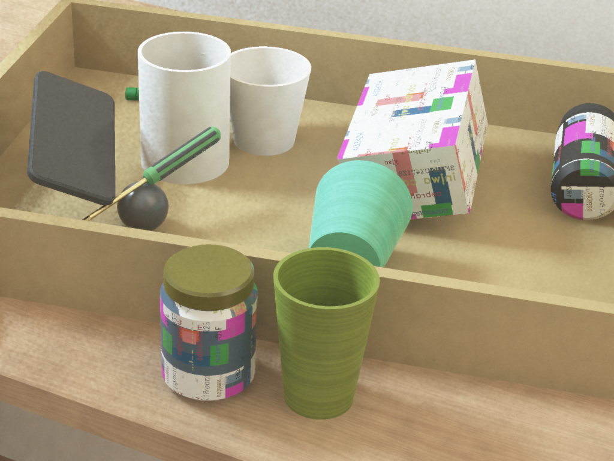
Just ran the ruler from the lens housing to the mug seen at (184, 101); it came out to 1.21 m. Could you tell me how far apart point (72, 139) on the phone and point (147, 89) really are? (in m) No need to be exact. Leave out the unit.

0.09

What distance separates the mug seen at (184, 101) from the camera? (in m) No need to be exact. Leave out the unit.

1.21

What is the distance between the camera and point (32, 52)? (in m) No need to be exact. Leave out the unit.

1.33

